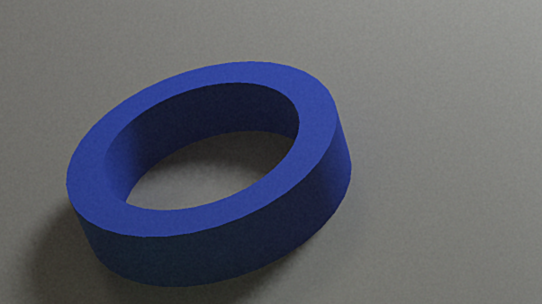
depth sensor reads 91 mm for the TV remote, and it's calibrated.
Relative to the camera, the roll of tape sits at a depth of 498 mm.
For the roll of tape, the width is 100 mm.
